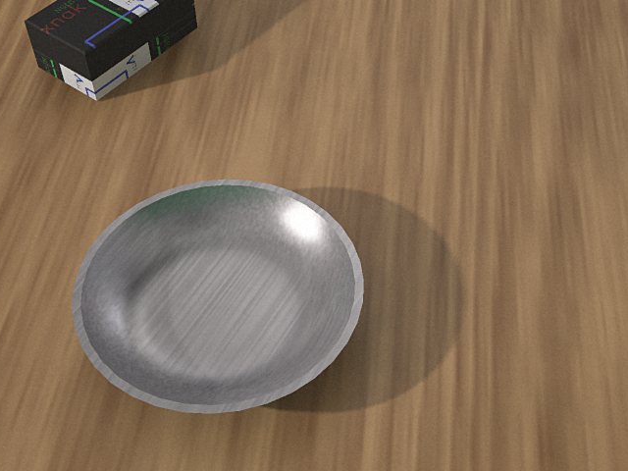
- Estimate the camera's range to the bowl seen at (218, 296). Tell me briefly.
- Approximately 32.5 cm.
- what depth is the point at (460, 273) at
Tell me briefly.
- Roughly 33.6 cm from the viewpoint.
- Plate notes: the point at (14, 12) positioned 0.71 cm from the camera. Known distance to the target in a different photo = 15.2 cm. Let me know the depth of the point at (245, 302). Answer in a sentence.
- That's 32.3 cm.
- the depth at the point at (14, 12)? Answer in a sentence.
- Roughly 44.4 cm. The 0.71 cm figure must have the wrong number or unit.
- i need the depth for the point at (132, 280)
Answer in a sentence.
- The camera is 32.7 cm from the point at (132, 280).
